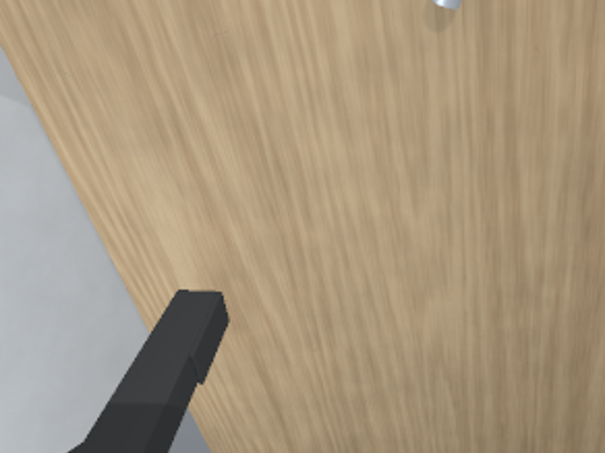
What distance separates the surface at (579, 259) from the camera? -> 45.9 centimeters
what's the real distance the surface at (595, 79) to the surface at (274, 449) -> 60.5 centimeters
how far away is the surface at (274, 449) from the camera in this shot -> 76.2 centimeters
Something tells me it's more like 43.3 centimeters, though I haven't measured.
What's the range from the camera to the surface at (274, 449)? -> 76.2 centimeters
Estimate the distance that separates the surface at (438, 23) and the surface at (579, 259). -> 25.4 centimeters
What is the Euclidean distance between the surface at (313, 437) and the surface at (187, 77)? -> 48.1 centimeters
